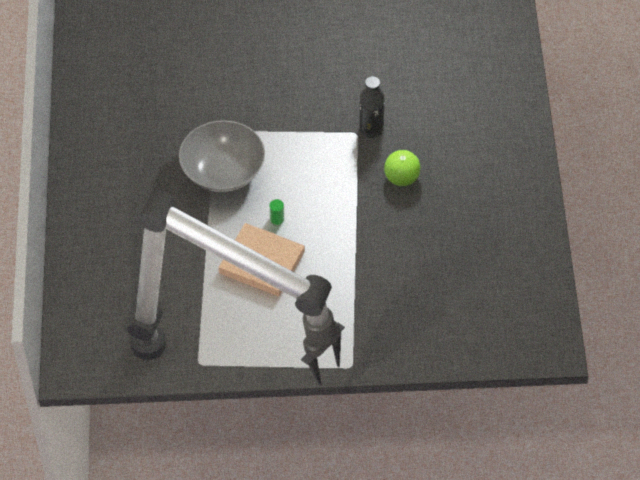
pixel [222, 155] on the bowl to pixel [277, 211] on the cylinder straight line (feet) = 0.7
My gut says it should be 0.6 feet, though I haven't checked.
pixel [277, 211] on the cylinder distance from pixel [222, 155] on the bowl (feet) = 0.7
